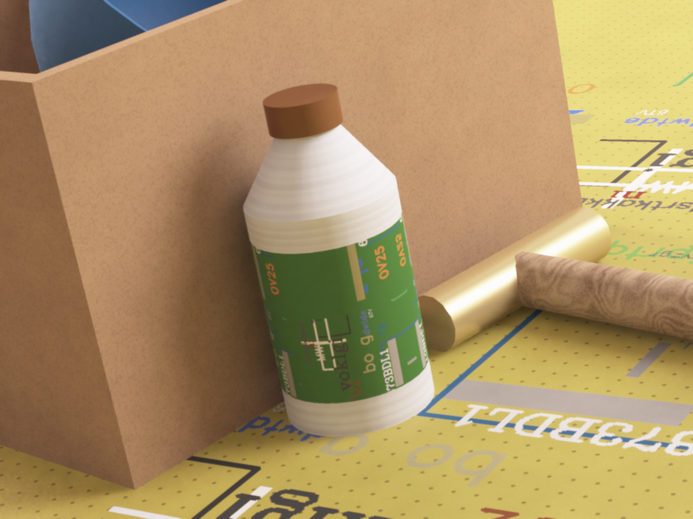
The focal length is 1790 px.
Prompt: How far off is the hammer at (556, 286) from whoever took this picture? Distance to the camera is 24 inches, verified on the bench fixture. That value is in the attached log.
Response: You said it's 24 inches.

